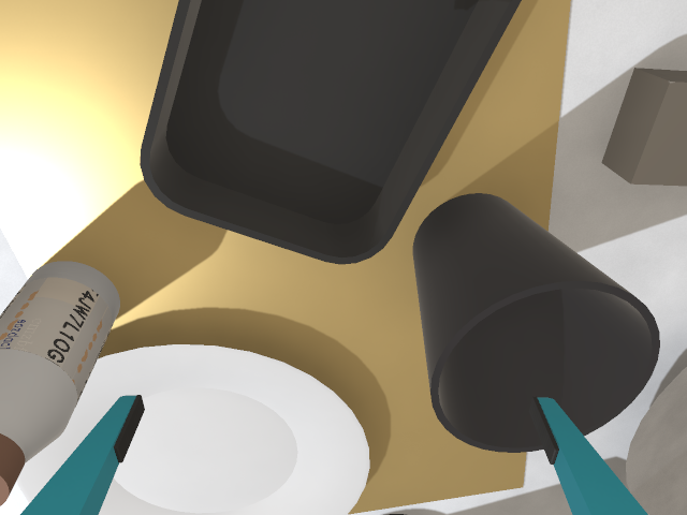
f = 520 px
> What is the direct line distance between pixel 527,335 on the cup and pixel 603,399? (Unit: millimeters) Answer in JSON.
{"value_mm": 49}
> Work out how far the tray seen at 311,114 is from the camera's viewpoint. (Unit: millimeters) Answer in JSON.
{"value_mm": 230}
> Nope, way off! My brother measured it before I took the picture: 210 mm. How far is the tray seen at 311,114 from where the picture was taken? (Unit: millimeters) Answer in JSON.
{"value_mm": 210}
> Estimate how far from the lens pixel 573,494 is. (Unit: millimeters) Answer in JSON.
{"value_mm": 107}
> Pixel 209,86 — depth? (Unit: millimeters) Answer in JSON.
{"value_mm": 201}
